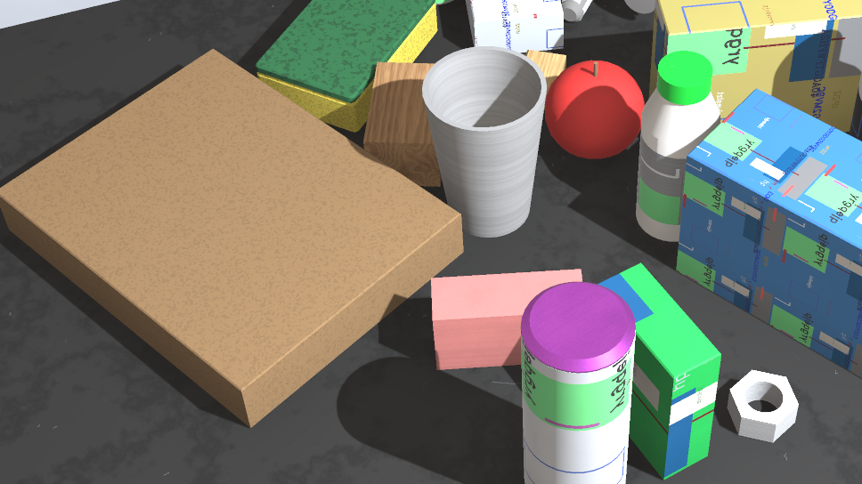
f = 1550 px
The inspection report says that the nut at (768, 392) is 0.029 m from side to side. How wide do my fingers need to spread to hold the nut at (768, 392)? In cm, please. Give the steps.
Actual span = 2.9 cm (your figure)
So the width is 2.9 cm.
